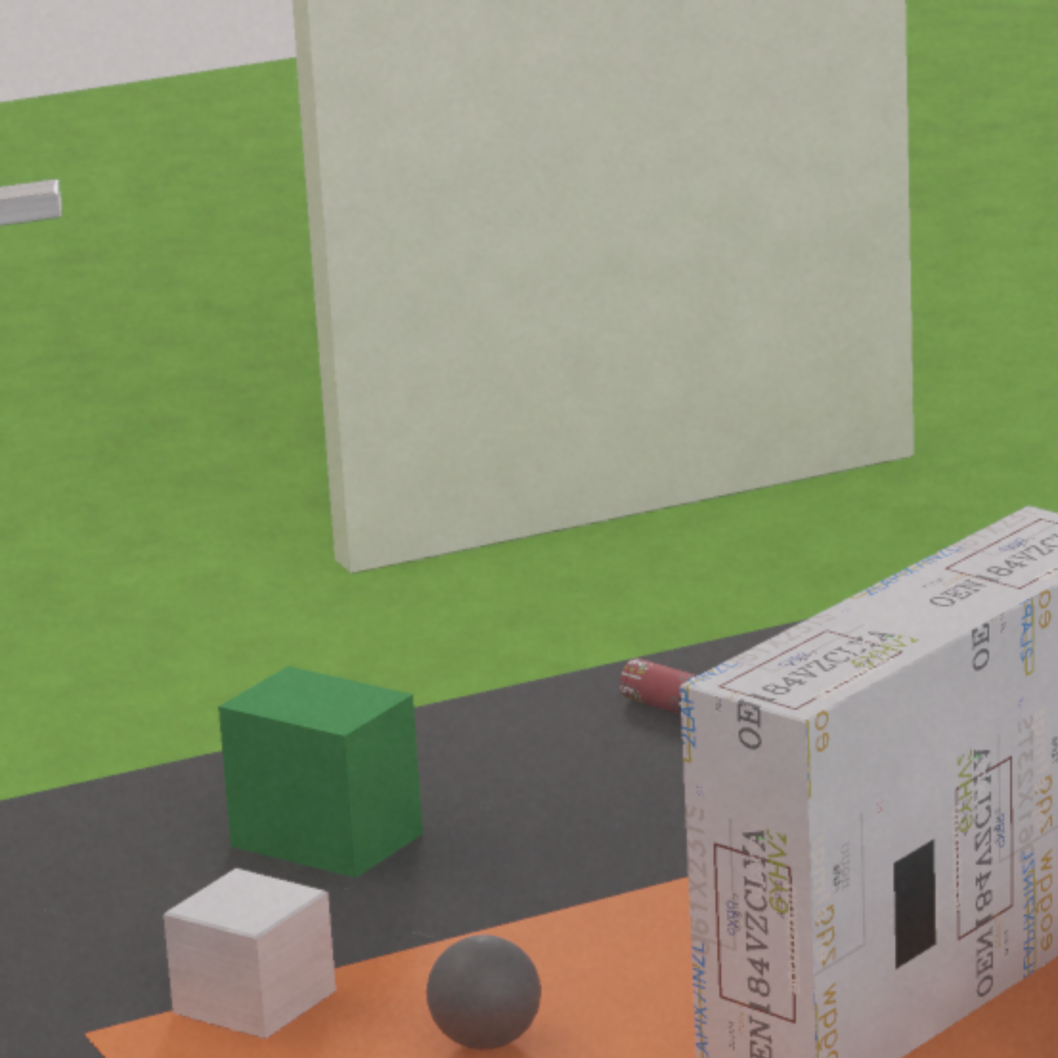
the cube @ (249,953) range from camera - 1.7 metres
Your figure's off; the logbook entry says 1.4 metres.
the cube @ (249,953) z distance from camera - 1.4 metres
